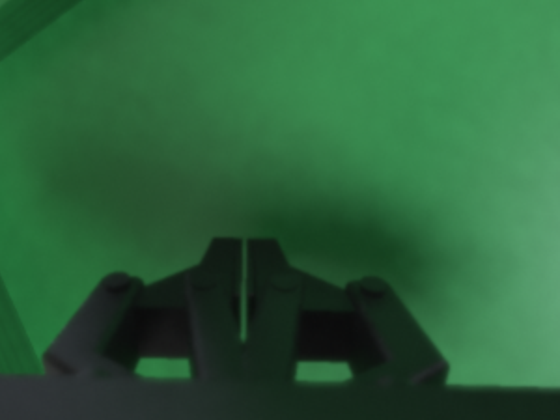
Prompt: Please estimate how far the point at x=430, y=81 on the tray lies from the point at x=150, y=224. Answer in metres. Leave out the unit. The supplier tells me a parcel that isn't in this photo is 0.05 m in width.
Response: 0.07

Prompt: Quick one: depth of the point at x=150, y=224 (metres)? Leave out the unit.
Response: 0.12

